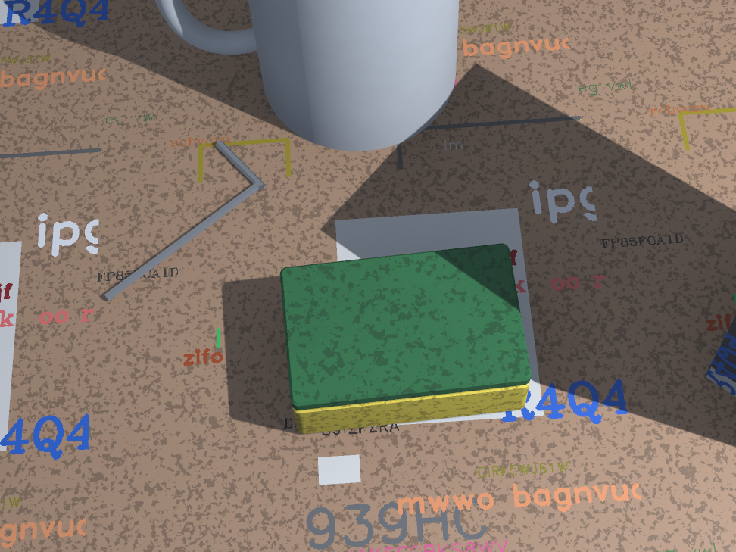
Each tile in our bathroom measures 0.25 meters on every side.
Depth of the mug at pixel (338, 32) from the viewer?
Estimated at 0.476 meters.
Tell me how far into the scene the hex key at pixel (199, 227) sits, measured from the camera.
Close to 0.529 meters.
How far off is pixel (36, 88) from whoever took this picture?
It's 0.568 meters away.
